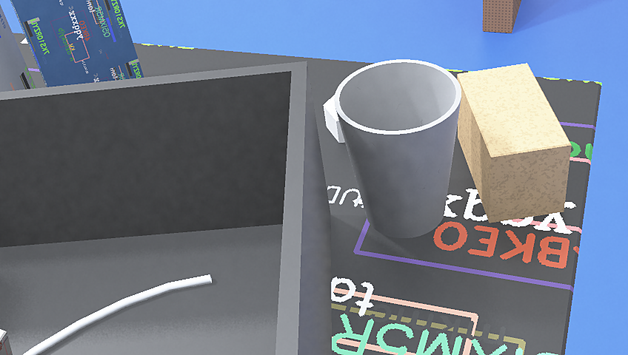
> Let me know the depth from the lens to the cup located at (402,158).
44.4 cm
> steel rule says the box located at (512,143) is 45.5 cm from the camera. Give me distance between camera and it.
45.5 cm
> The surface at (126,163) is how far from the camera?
47.1 cm
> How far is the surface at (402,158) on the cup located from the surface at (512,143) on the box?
7 cm
